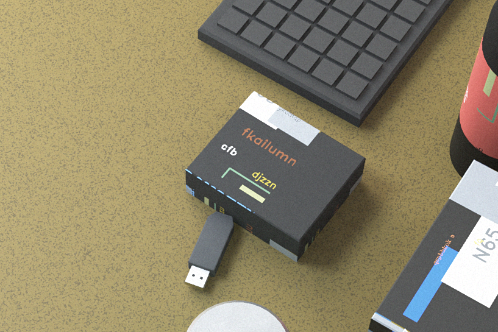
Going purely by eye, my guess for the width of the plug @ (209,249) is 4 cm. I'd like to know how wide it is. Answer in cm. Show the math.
Distance ~ 78.8 cm
Edge pixels: (195, 245), (222, 256)
Size in pixels = sqrt((222 - 195)**2 + (256 - 245)**2) = 29 px
Focal length ~ 1270 px
True size = distance * size in pixels / focal length = 78.8 * 29 / 1270 = 1.8 cm
